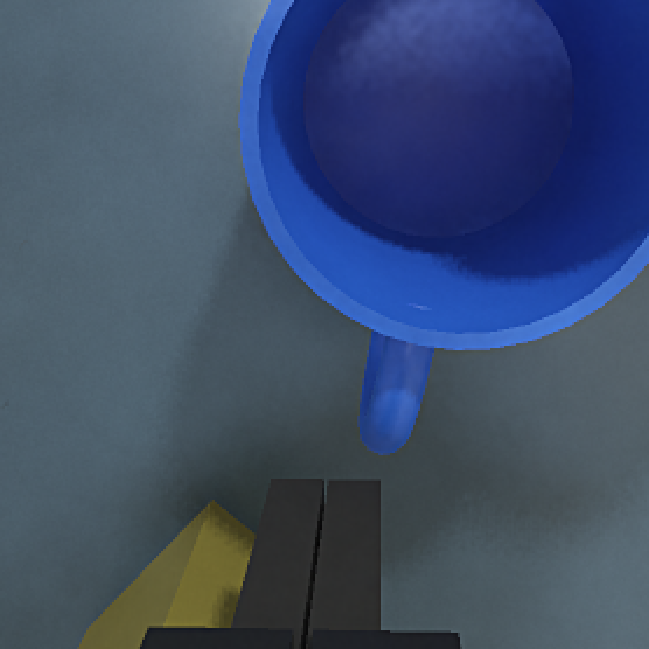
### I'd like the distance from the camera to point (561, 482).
Approx. 0.251 m.

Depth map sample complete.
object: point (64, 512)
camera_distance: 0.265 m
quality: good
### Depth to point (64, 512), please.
0.265 m.

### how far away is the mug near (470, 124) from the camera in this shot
Approx. 0.219 m.

